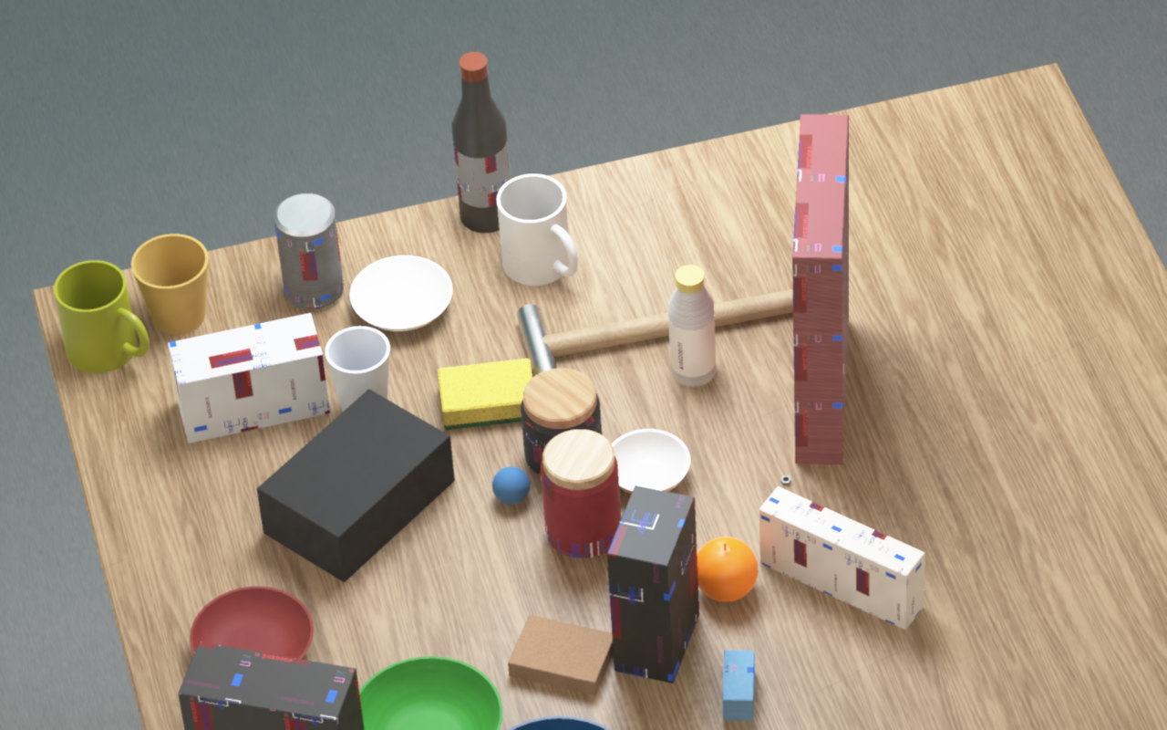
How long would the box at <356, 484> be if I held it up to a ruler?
That's around 0.19 m.
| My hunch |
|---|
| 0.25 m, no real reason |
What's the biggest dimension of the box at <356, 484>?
close to 0.19 m
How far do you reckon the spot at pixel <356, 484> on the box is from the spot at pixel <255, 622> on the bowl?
Approximately 0.18 m.
